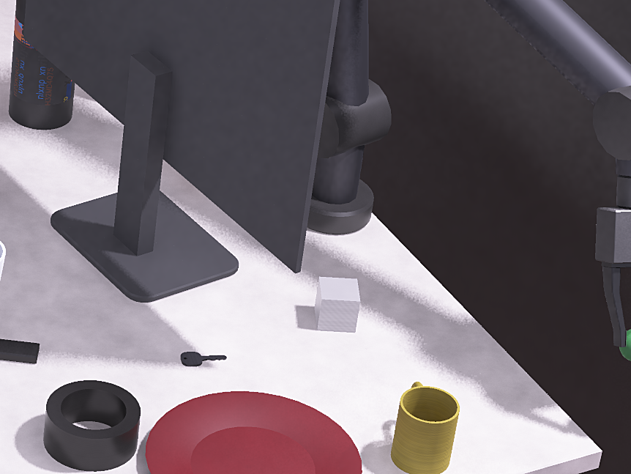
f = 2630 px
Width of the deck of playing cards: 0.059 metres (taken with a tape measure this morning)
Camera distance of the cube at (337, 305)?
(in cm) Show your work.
True size ≈ 5.5 cm
Edges: (315, 303), (359, 306)
Apparent size = √((359 − 315)² + (306 − 303)²) = 44 px
Distance = focal length × true size / apparent size = 2630 × 5.5 / 44 = 328.8 cm
